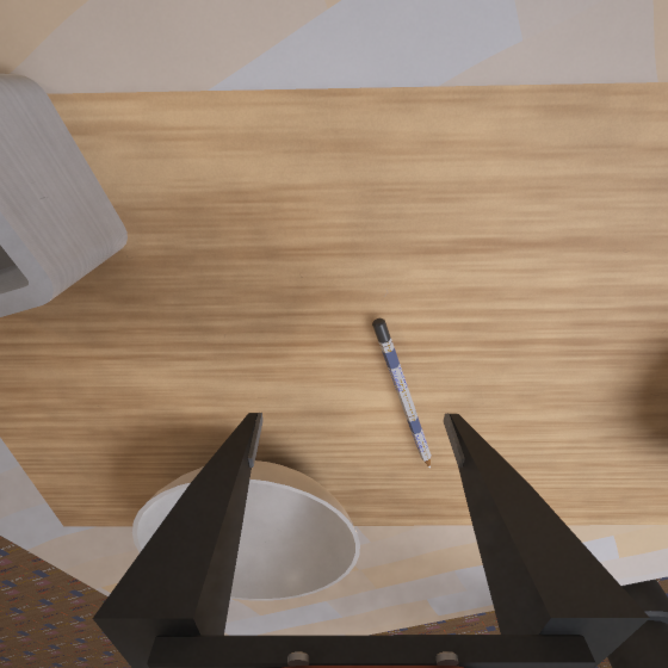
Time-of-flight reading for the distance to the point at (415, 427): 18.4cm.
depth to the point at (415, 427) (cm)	18.4
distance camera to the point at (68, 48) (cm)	10.9
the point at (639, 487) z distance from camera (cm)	21.6
